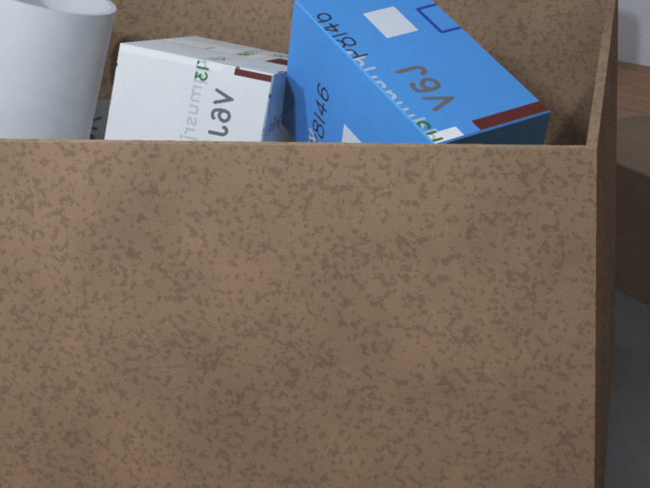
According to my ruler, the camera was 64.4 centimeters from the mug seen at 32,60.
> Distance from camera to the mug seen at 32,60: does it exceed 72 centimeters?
Nope
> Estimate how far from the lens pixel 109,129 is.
62.5 centimeters
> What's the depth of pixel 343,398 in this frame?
53.4 centimeters
